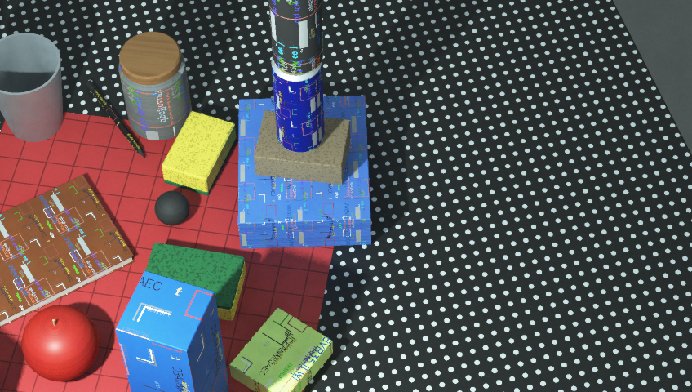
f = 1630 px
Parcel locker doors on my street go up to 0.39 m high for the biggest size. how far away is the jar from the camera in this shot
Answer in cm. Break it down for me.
Physical size ≈ 7.5 cm
Edge pixels: (123, 92), (187, 79)
Size in the image = sqrt((187 - 123)^2 + (92 - 79)^2) = 65 px
Depth = focal length * physical size / size in the image = 1630 * 7.5 / 65 = 188.1 cm
